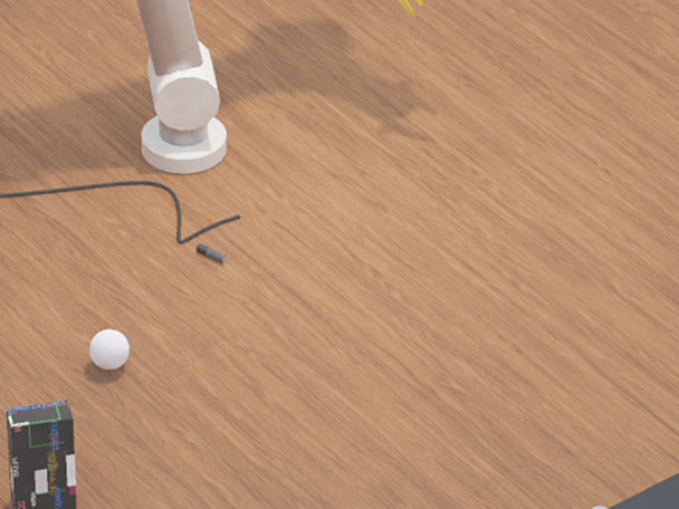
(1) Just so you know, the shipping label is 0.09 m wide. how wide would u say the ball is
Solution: 0.06 m
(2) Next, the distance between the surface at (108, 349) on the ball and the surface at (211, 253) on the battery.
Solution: 0.31 m
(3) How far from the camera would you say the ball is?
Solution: 4.73 m
